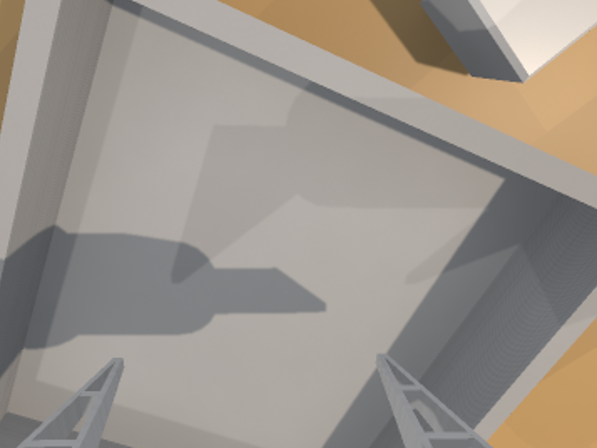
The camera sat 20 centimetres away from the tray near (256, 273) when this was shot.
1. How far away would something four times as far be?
That would be 80 centimetres.
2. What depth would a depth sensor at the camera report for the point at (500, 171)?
19.1 centimetres.
